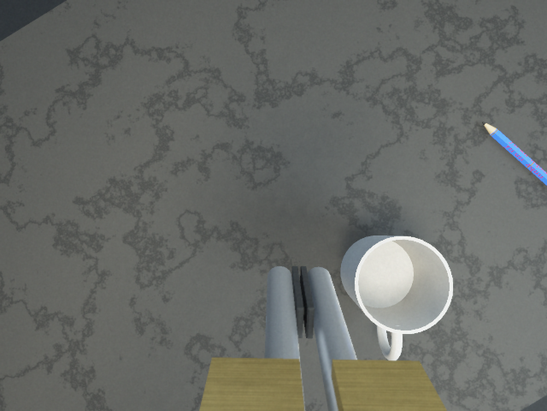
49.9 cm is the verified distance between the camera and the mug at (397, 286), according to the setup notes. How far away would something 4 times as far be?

199.6 cm

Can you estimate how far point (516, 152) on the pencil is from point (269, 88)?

34.6 cm

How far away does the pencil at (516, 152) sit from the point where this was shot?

49.7 cm

